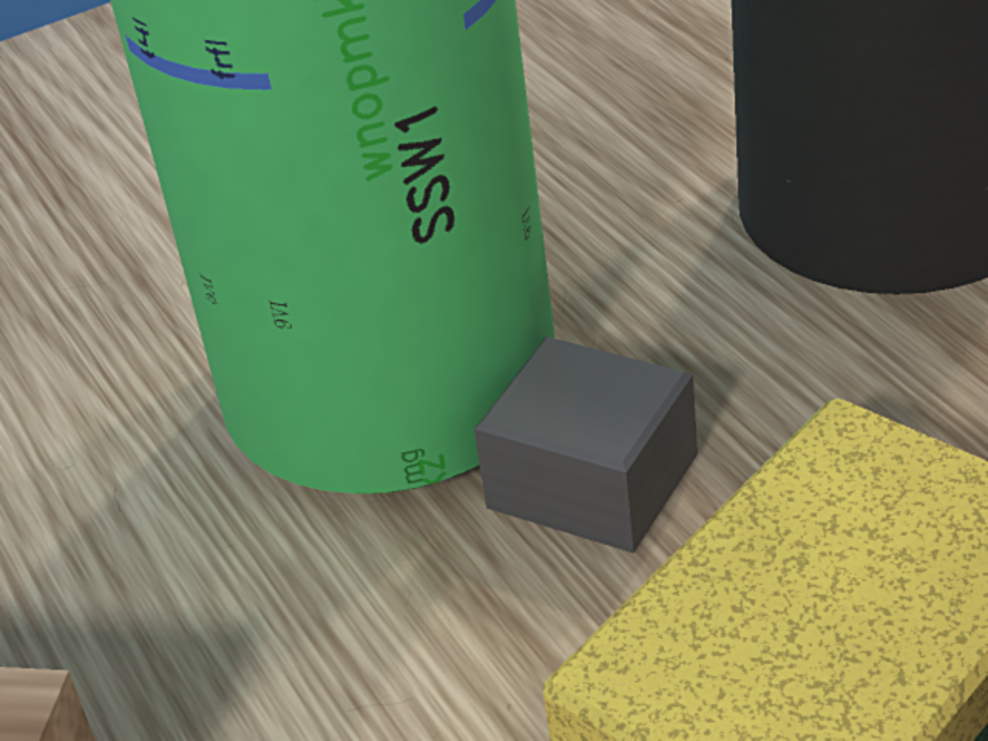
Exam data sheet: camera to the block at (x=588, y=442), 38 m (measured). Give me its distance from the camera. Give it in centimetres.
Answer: It looks closer to 38.1 centimeters, so I'd double-check that 38 m.
